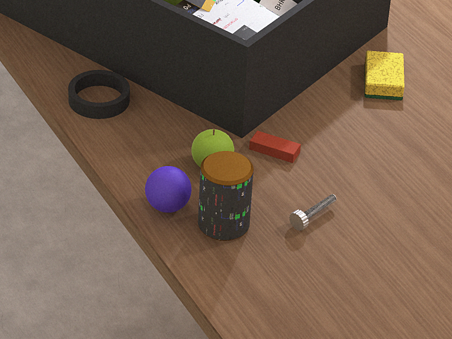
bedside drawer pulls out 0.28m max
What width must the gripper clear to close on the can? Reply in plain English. 0.07m
